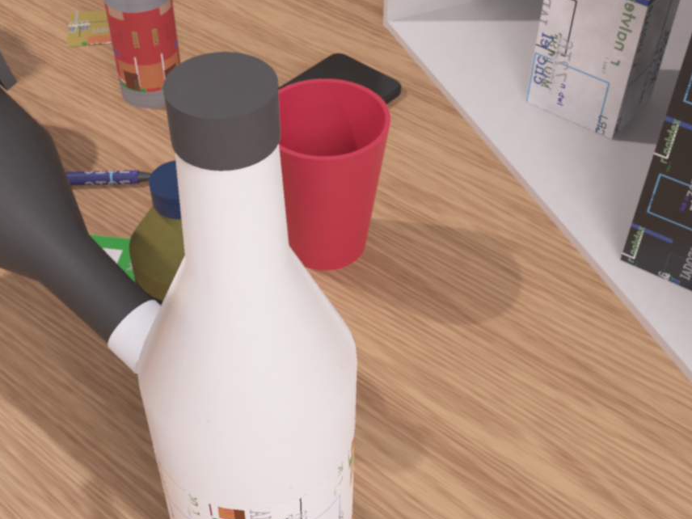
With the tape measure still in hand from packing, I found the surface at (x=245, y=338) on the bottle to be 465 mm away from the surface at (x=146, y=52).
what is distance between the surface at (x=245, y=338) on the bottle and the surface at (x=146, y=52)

465 mm

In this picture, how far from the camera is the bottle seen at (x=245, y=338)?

About 286 mm

